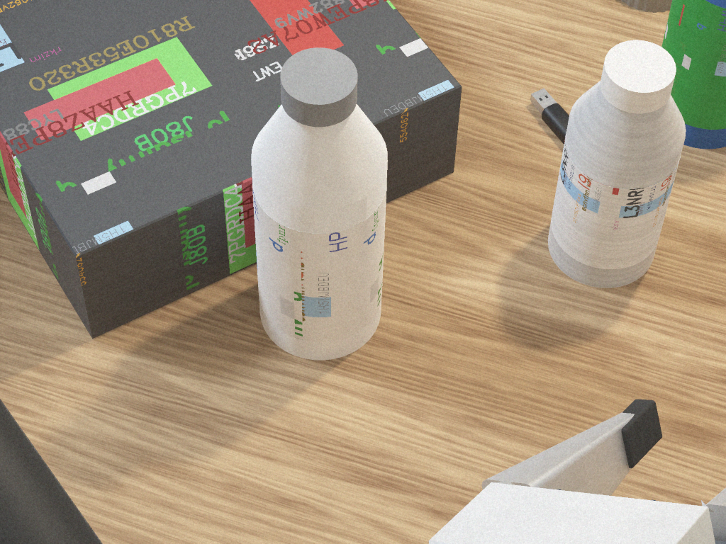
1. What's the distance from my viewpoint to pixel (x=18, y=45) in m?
0.789 metres
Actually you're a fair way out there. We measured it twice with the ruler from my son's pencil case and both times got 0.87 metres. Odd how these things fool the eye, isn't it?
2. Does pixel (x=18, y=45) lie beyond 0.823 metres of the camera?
yes
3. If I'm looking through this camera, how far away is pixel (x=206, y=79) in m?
0.858 metres
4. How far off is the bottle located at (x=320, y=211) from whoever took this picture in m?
0.746 metres
